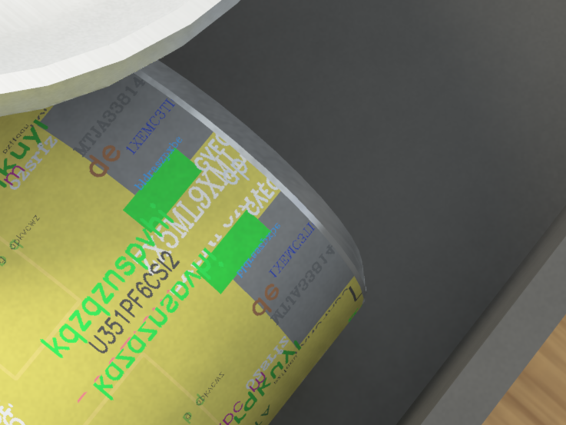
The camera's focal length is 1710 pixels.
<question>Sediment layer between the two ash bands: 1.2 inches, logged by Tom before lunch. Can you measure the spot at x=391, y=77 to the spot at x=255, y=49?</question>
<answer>1.1 inches.</answer>
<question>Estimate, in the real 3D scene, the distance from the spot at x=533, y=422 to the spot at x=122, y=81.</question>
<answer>4.6 inches.</answer>
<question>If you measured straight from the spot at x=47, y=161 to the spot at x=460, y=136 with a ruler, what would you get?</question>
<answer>4.2 inches.</answer>
